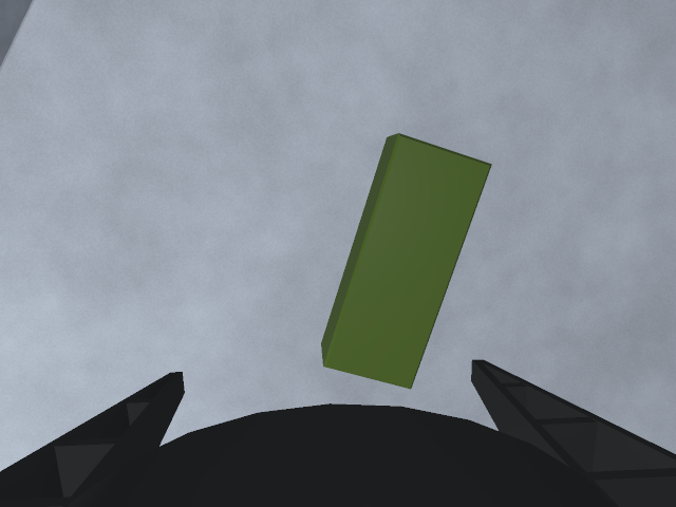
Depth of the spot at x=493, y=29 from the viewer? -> ~20.1 cm.
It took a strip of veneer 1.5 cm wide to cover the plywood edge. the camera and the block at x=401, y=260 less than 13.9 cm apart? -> Nope.
